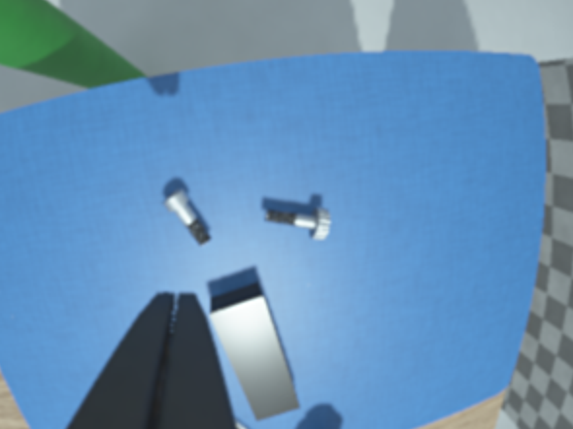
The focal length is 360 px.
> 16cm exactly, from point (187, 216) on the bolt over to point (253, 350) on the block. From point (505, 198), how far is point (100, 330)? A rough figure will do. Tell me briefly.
It comes to 55cm.
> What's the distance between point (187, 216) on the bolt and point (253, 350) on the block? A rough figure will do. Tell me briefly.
The stated value is 16cm.
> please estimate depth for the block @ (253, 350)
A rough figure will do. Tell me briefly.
That's 37cm.
